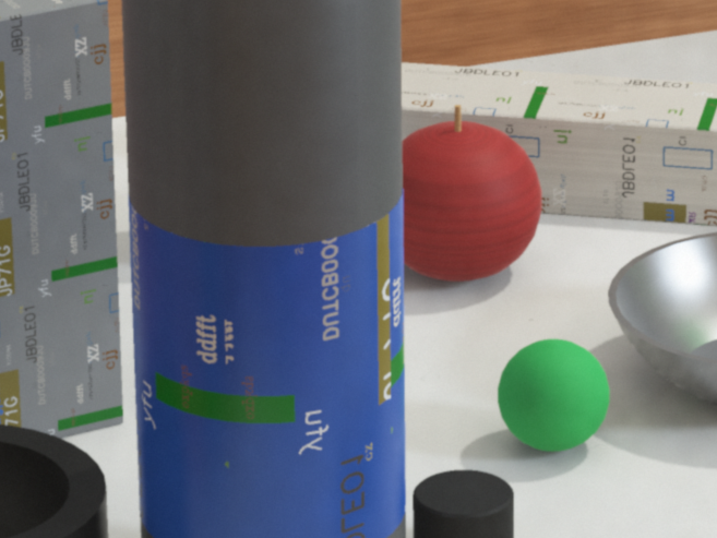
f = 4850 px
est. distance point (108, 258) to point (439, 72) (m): 0.26
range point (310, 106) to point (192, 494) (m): 0.14
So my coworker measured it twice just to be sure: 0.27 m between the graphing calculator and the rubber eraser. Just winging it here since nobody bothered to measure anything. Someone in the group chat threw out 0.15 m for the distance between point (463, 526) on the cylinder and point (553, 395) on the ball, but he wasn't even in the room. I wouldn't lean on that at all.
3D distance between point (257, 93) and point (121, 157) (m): 0.47
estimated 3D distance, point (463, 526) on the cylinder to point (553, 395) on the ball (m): 0.09
